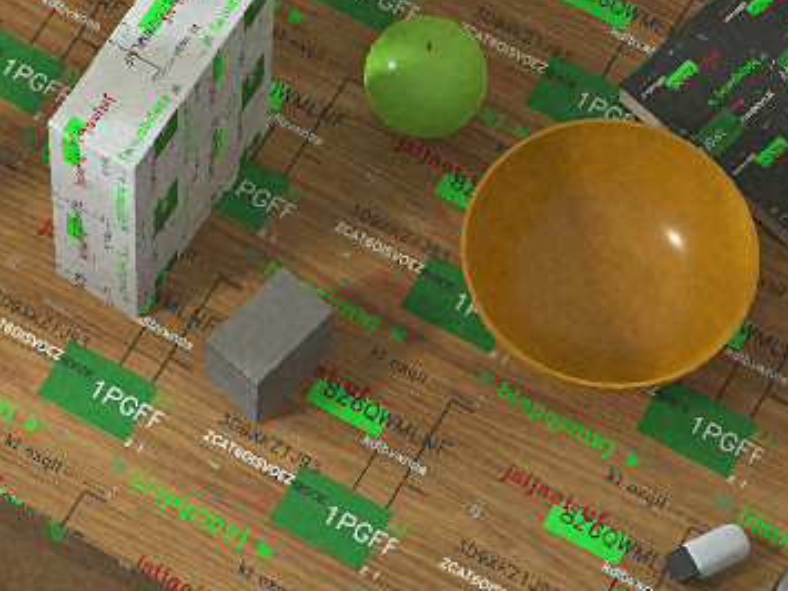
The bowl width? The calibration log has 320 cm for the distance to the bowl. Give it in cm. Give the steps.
Depth = 320.0 cm (given)
Edge pixels: (506, 151), (711, 356)
Span in the image = √((711 - 506)² + (356 - 151)²) = 290 px
Focal length ≈ 4090 px
Physical span = depth · span in the image / focal length = 320.0 · 290 / 4090 = 22.7 cm
